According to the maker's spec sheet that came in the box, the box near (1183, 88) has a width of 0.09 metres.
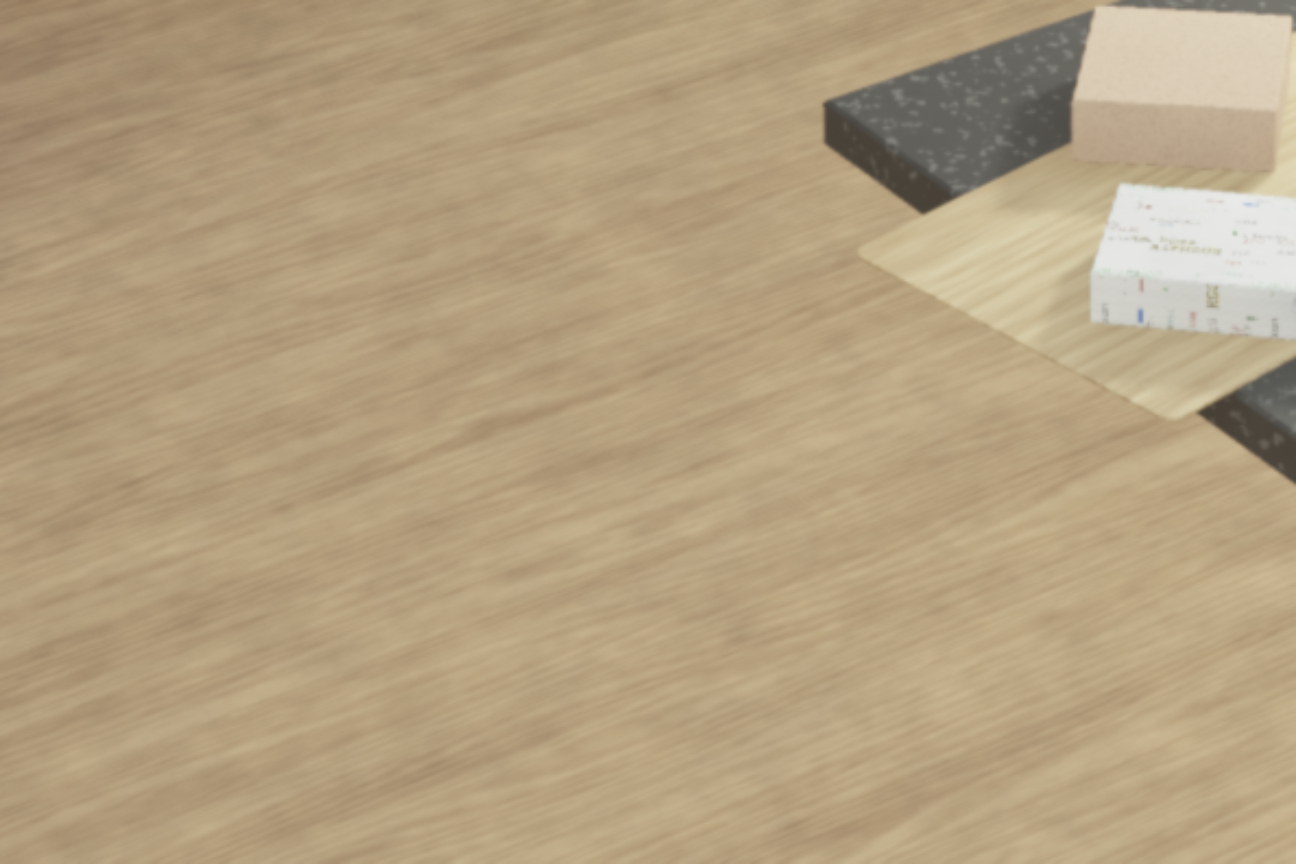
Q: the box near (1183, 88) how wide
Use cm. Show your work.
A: Actual size ~ 9.0 cm (from the question)
So the width is 9.0 cm.
